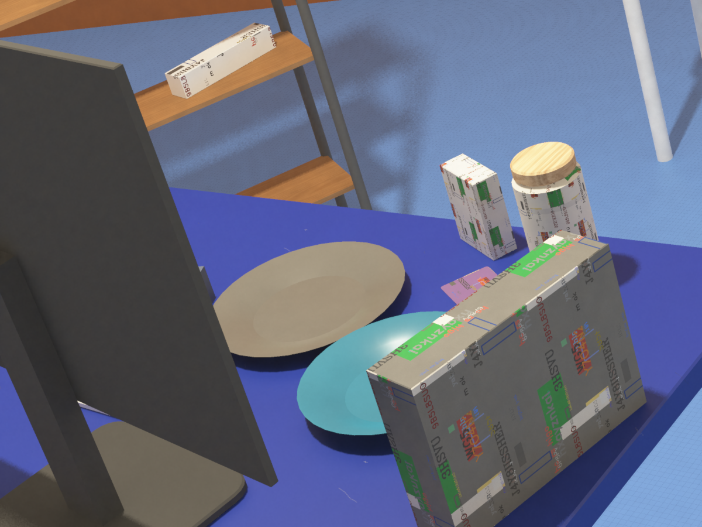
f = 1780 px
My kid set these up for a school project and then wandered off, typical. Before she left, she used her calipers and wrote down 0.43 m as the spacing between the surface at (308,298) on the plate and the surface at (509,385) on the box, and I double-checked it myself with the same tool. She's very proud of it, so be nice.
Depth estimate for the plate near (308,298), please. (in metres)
1.72 metres.

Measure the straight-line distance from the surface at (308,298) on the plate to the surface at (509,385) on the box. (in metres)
0.43 metres.

